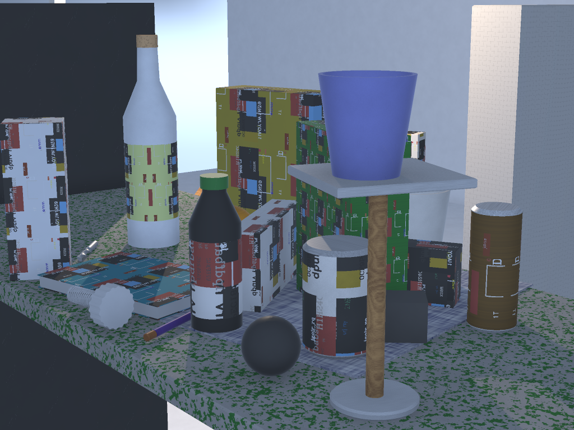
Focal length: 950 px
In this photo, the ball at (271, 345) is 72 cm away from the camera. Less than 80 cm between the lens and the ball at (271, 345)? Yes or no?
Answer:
yes
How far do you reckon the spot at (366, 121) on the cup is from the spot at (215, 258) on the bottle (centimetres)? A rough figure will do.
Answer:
26 cm
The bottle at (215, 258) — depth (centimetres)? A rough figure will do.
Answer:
82 cm
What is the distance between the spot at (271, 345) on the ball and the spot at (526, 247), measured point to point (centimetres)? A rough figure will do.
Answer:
163 cm
